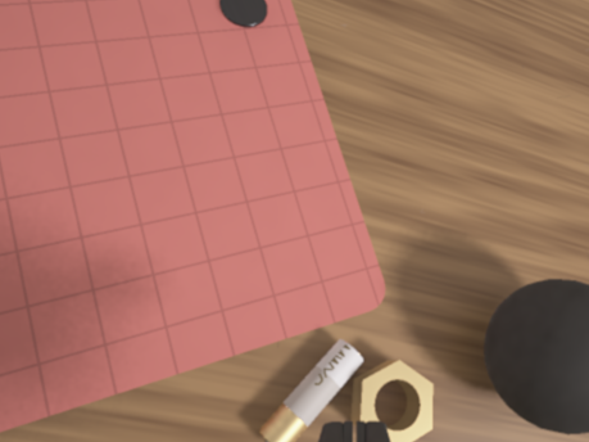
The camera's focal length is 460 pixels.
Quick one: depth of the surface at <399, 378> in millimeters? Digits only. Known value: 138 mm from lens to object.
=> 138
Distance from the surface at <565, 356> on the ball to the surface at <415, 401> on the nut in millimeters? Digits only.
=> 49
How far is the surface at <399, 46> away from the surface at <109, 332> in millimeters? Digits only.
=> 151
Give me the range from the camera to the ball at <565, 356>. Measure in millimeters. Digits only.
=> 113
